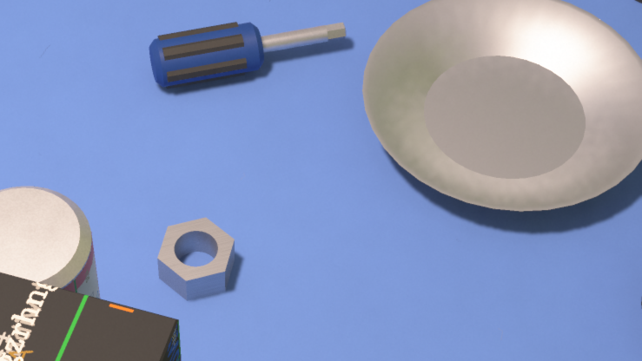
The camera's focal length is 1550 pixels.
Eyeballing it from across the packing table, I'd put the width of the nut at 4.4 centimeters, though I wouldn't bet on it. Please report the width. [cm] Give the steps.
Depth ≈ 71.3 cm
Edge pixels: (158, 268), (234, 250)
Size in pixels = sqrt((234 - 158)^2 + (268 - 250)^2) = 78 px
True size = depth * size in pixels / focal length = 71.3 * 78 / 1550 = 3.6 cm
